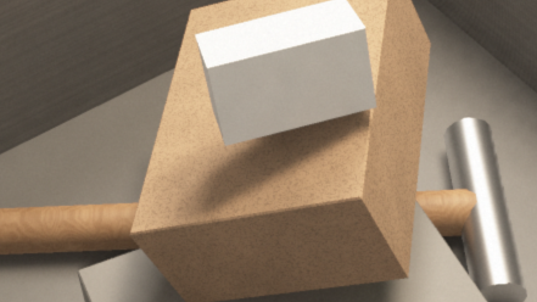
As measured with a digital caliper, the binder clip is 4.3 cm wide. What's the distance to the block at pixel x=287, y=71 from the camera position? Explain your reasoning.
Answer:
Actual span ≈ 6.6 cm
Opposite edges: (209, 90), (368, 50)
Span in the image = sqrt((368 - 209)^2 + (90 - 50)^2) = 164 px
Focal length ≈ 1150 px
Depth = focal length * actual span / span in the image = 1150 * 6.6 / 164 = 46.3 cm
